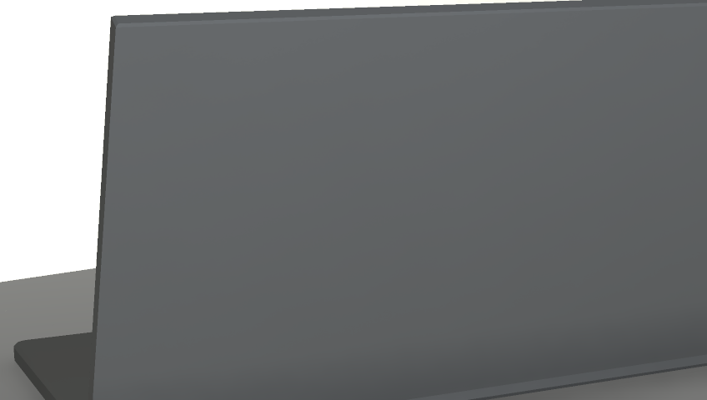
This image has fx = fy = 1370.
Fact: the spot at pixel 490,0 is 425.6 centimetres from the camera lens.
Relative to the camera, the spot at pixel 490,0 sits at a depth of 425.6 centimetres.
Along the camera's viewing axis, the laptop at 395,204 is 58.6 centimetres out.
